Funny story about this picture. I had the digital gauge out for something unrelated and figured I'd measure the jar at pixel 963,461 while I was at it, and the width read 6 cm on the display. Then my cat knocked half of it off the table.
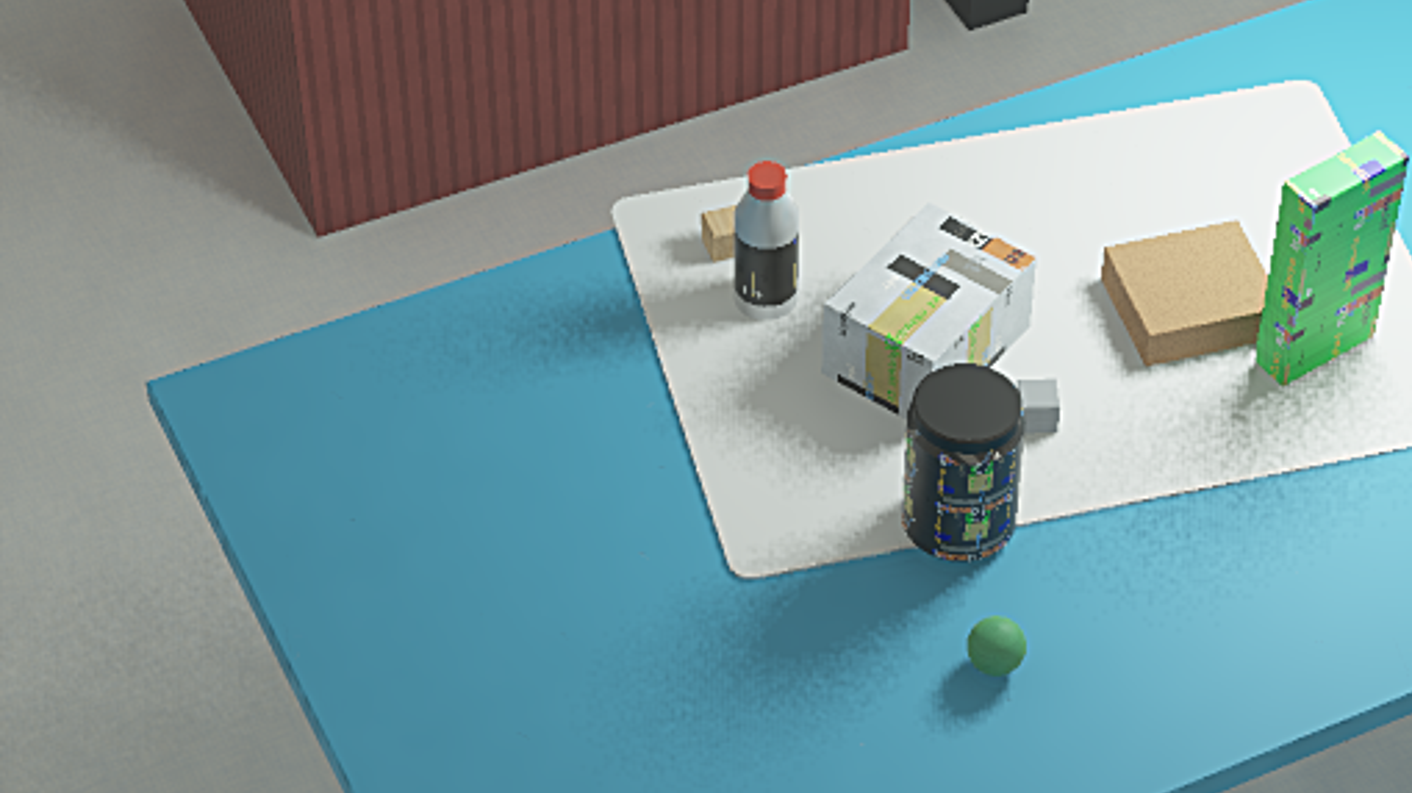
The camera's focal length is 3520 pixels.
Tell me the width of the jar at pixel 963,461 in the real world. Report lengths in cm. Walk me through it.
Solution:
Real size ≈ 6.0 cm, as given
Answer: 6.0 cm
